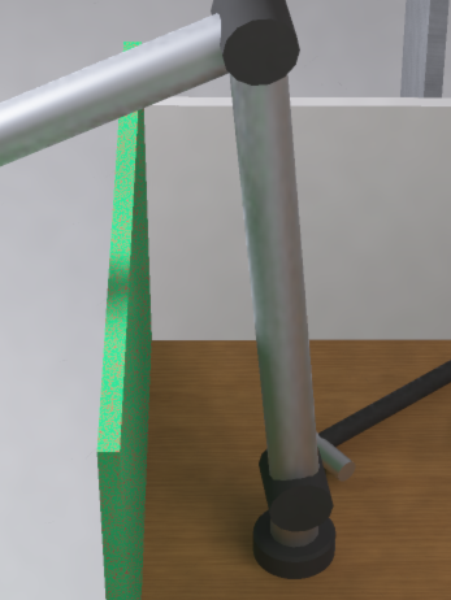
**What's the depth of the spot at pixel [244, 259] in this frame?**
approximately 9.7 feet

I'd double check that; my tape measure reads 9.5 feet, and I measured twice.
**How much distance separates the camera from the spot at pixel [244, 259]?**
9.5 feet

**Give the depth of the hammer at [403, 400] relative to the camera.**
approximately 8.1 feet

